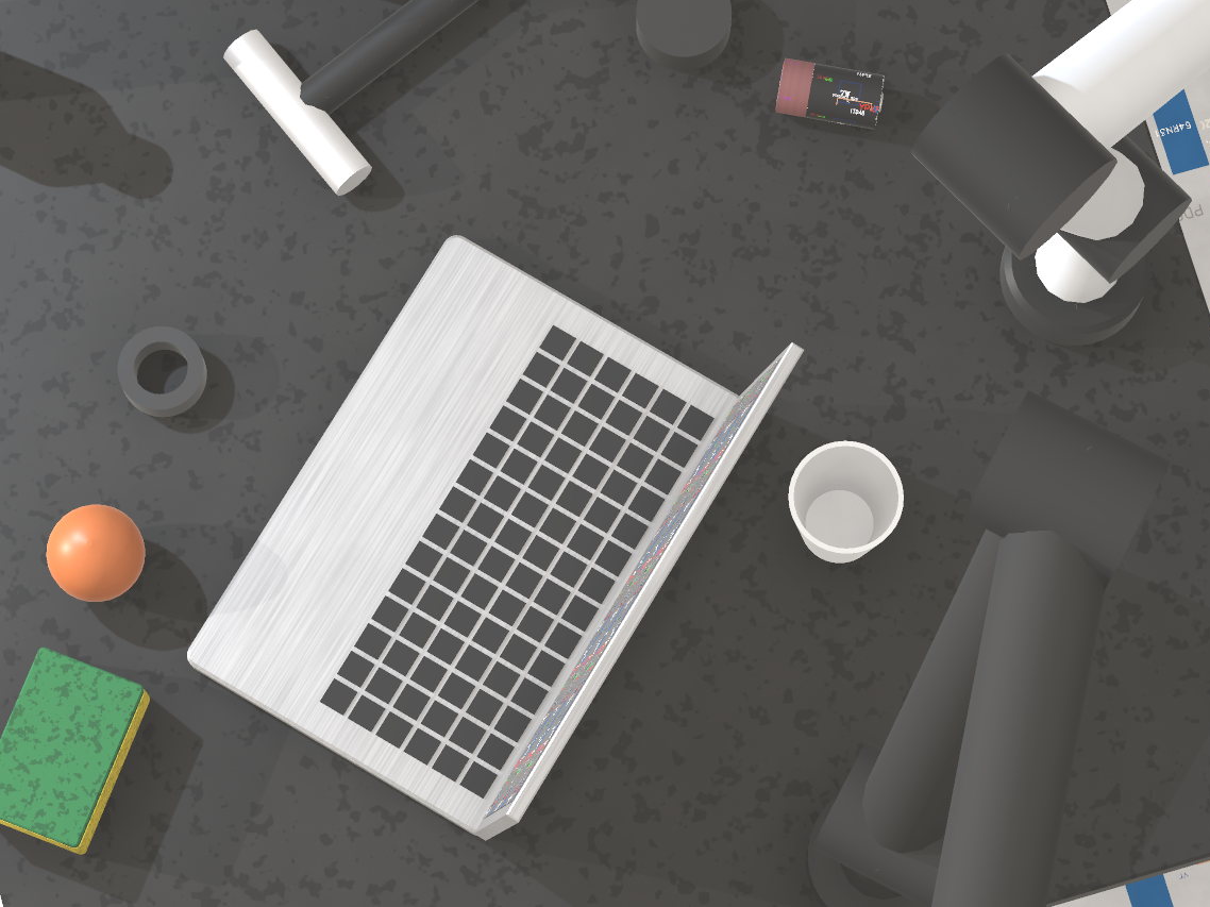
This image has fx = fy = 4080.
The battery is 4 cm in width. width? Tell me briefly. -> According to the information above, 4 cm.
